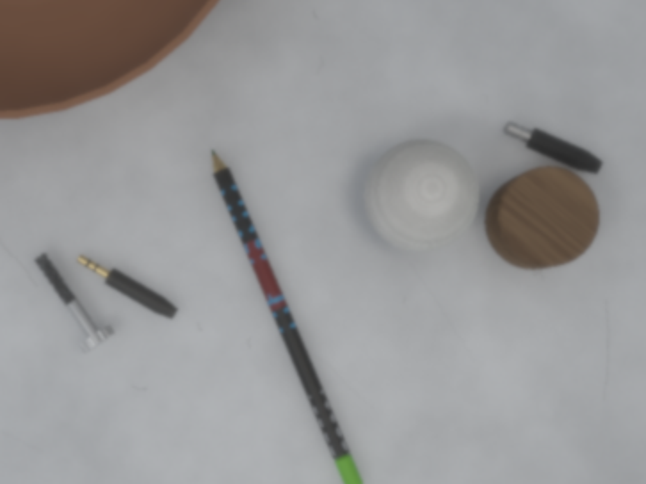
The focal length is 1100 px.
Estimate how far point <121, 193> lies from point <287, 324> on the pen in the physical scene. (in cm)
About 8.4cm.
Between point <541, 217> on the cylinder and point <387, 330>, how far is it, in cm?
About 7.3cm.
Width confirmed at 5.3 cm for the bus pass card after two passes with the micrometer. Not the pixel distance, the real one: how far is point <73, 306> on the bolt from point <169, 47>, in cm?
About 10.9cm.
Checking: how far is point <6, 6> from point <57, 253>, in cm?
About 10cm.
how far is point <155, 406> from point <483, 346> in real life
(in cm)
About 13.2cm.
